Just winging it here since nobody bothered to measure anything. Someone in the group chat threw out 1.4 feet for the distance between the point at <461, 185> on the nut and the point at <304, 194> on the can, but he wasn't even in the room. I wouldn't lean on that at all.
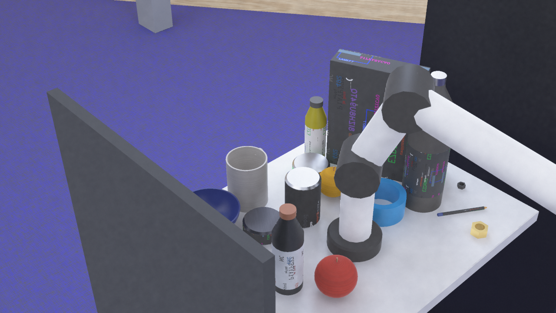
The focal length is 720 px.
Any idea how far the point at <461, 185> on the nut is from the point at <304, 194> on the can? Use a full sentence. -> Taking depth into account, the point at <461, 185> on the nut and the point at <304, 194> on the can are 1.3 feet apart.
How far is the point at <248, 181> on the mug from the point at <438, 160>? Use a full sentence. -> The point at <248, 181> on the mug and the point at <438, 160> are 1.3 feet apart.
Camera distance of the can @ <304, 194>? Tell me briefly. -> The can @ <304, 194> is at a depth of 4.7 feet.
